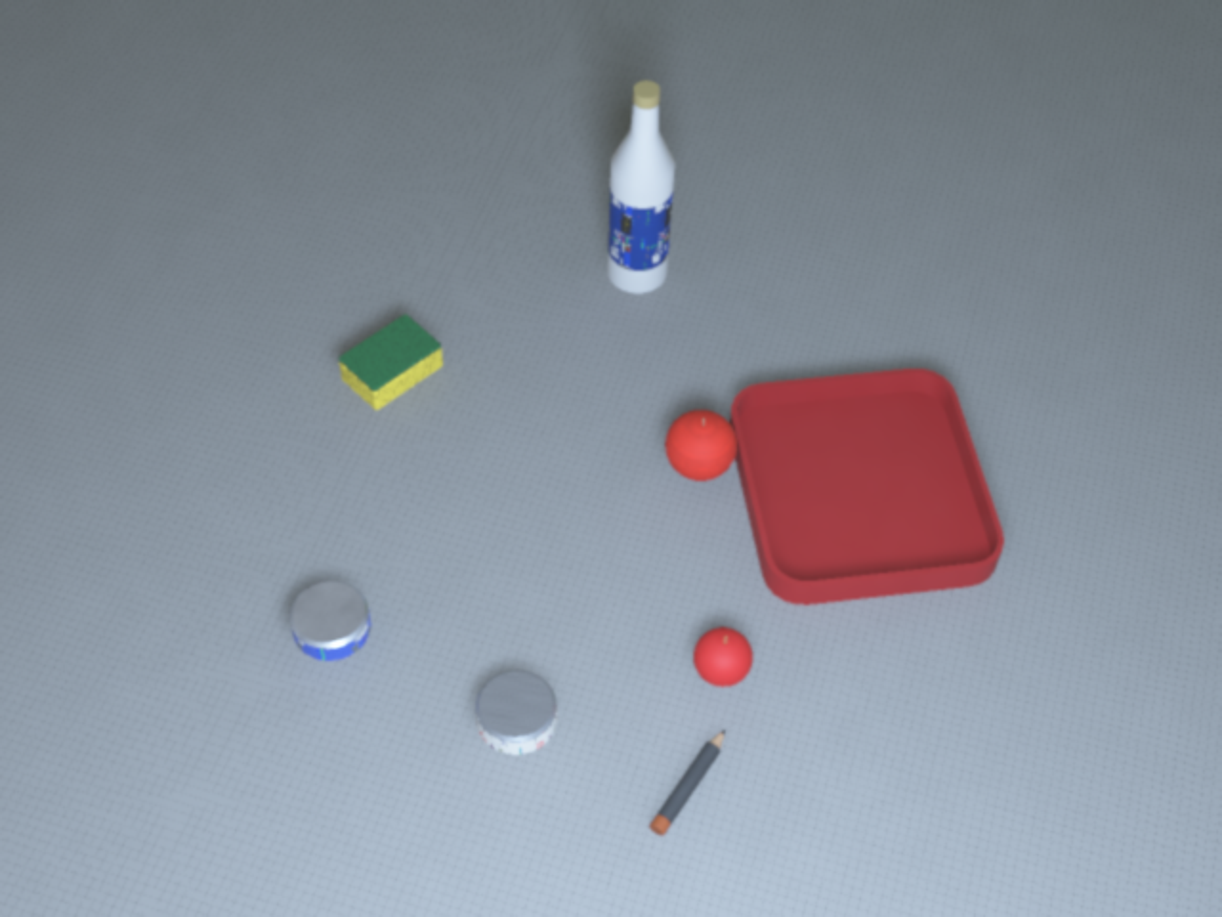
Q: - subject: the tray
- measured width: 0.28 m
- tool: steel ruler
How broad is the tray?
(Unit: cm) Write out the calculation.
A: True span = 28.0 cm (your figure)
Answer: 28.0 cm
